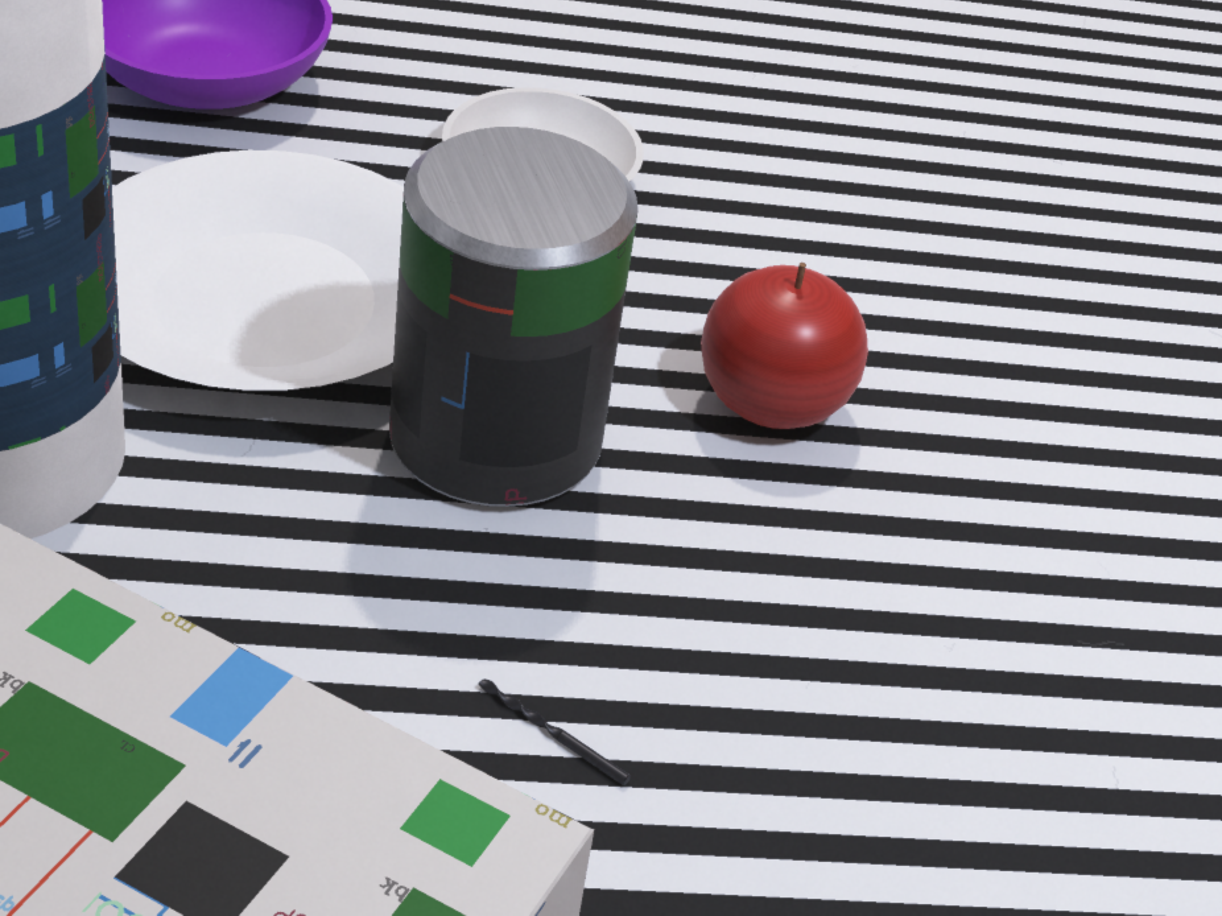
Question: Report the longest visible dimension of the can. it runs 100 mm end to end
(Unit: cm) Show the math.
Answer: Physical size ≈ 10.0 cm, as given
Answer: 10.0 cm
